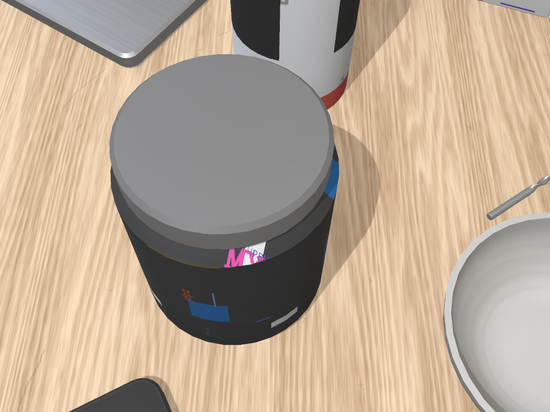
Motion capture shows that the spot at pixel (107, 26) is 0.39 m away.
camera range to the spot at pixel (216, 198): 0.209 m
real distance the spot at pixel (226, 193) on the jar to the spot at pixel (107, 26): 0.229 m
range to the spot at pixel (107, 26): 0.39 m
